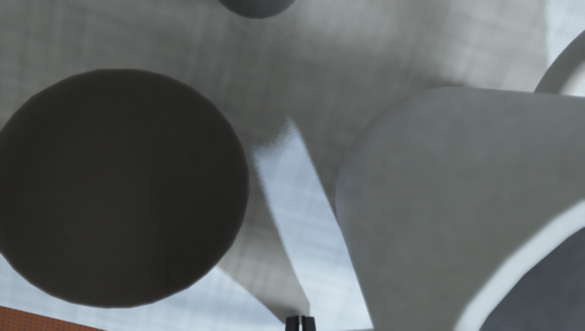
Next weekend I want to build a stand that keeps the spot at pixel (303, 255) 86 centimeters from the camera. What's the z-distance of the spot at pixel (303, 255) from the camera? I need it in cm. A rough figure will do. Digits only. 14
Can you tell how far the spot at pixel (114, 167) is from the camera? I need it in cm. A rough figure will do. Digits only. 7
